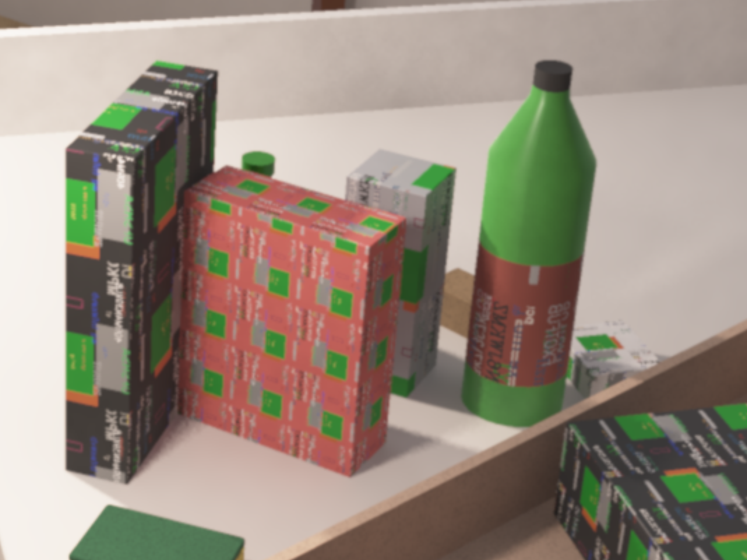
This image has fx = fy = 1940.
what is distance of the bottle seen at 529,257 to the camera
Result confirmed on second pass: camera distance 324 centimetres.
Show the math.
Depth: about 324.0 cm (as stated)
There's nothing to calculate: the depth is 324.0 cm.
